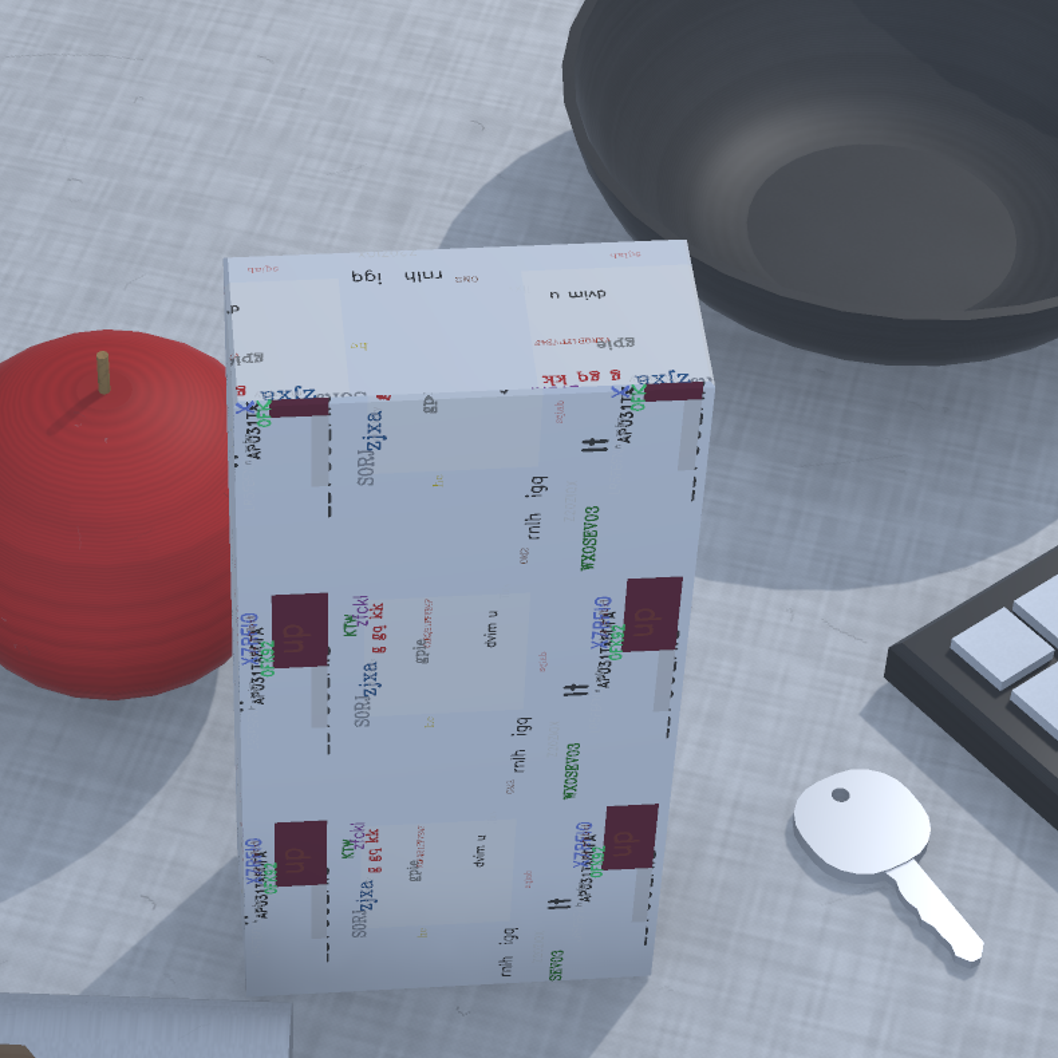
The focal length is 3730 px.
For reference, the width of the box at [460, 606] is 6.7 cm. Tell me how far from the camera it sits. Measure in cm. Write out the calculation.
Actual span = 6.7 cm (from the question)
Edges: (231, 623), (689, 612)
Apparent span = sqrt((689 - 231)^2 + (623 - 612)^2) = 458 px
Depth = focal length * actual span / apparent span = 3730 * 6.7 / 458 = 54.6 cm
